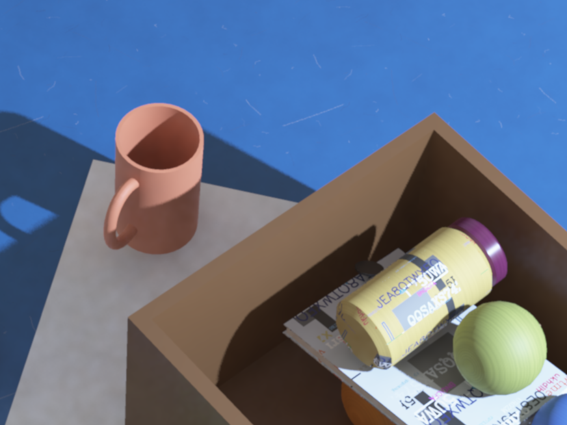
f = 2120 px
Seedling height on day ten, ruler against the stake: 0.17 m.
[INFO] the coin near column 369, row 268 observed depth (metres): 1.64
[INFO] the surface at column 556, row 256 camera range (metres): 1.57
